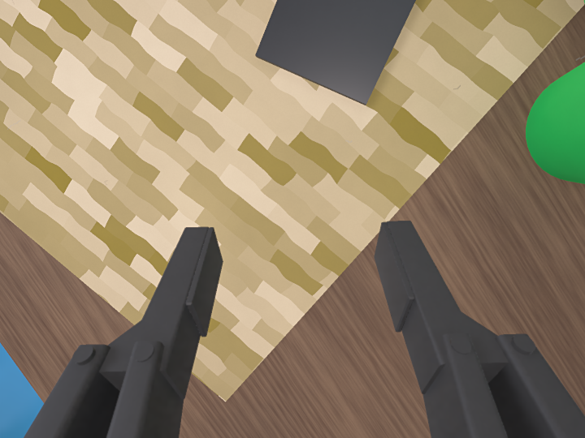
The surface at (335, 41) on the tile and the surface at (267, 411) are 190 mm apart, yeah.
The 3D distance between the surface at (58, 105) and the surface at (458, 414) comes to 205 mm.
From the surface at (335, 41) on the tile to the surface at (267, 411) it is 190 mm.
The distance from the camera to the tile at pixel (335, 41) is 131 mm.
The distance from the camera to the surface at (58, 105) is 155 mm.
